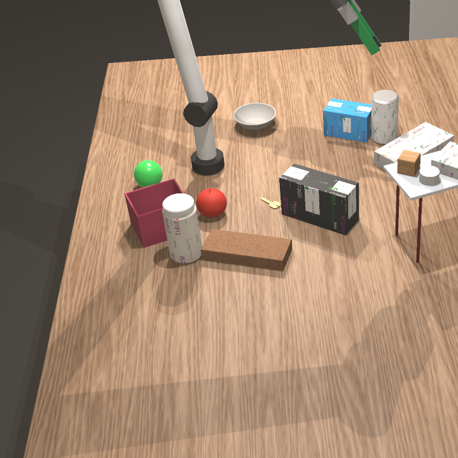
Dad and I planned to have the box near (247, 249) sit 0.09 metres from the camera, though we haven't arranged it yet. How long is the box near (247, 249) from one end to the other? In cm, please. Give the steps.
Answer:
Distance ≈ 183.3 cm
Endpoints: (204, 243), (289, 255)
Span in pixels = √((289 - 204)² + (255 - 243)²) = 86 px
Focal length ≈ 870 px
Real span = distance × span in pixels / focal length = 183.3 × 86 / 870 = 18.1 cm
